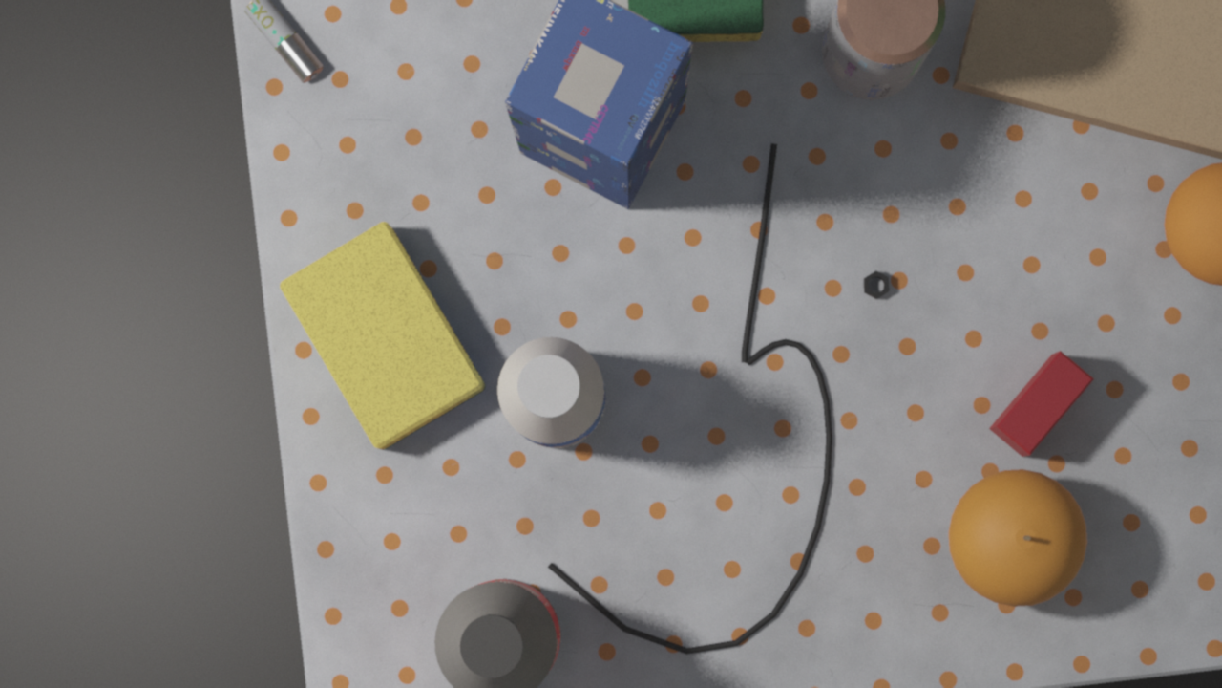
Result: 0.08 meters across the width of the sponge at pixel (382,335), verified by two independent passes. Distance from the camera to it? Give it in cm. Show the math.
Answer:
True size = 8.0 cm (given)
Edges: (327, 368), (436, 303)
Apparent size = √((436 − 327)² + (368 − 303)²) = 127 px
Focal length ≈ 3110 px
Distance from the camera = focal length × true size ÷ apparent size = 3110 × 8.0 ÷ 127 = 195.9 cm
